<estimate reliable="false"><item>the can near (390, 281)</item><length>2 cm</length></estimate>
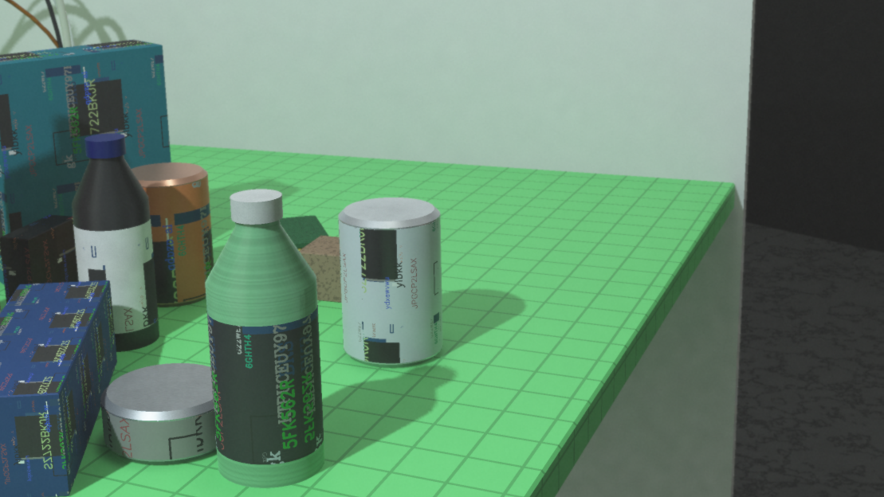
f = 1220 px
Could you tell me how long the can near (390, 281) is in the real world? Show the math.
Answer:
Depth ≈ 88.6 cm
Edge pixels: (389, 197), (392, 367)
Apparent size = √((392 − 389)² + (367 − 197)²) = 170 px
Physical size = depth × apparent size / focal length = 88.6 × 170 / 1220 = 12.3 cm
